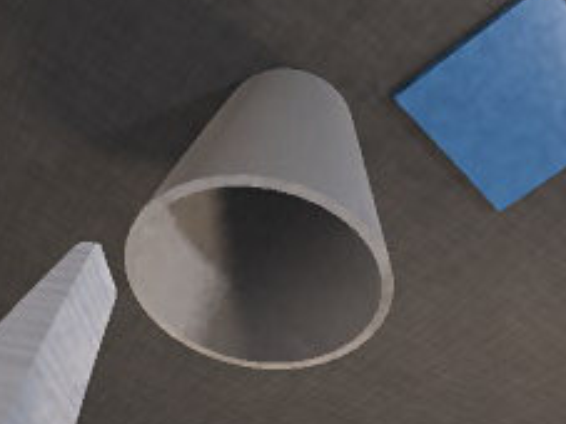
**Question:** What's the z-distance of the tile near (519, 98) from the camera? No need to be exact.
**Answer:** 19 cm

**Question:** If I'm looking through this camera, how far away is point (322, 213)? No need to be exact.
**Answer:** 20 cm

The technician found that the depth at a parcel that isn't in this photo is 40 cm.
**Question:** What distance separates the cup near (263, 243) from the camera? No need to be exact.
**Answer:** 20 cm

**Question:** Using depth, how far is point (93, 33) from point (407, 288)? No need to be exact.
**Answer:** 18 cm

